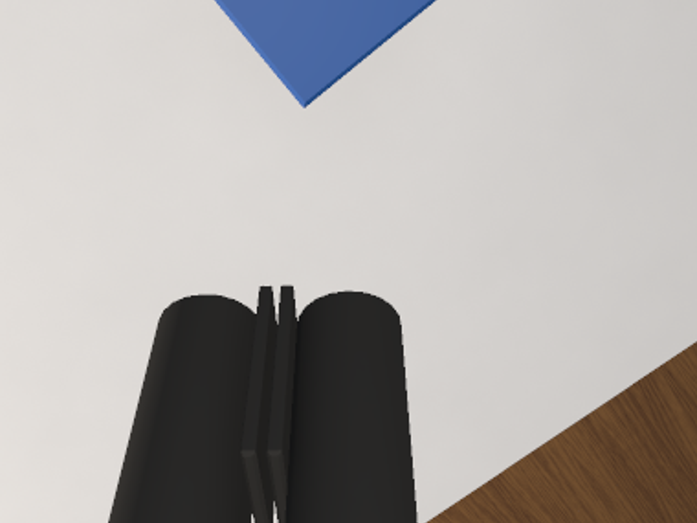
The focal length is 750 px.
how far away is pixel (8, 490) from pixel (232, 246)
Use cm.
About 12.6 centimeters.
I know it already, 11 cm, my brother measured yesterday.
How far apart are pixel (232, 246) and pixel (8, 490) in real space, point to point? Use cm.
11 centimeters.
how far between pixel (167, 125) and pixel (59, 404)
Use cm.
About 9.6 centimeters.
